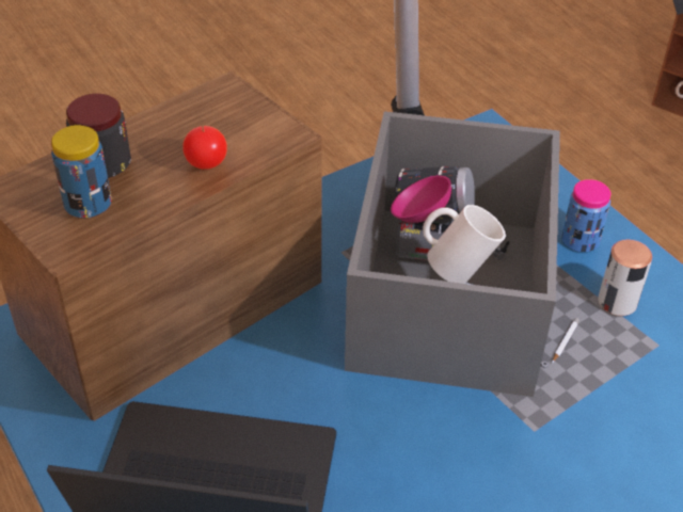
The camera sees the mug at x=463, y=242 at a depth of 1.59m.
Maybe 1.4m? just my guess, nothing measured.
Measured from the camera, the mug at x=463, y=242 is 1.59m away.
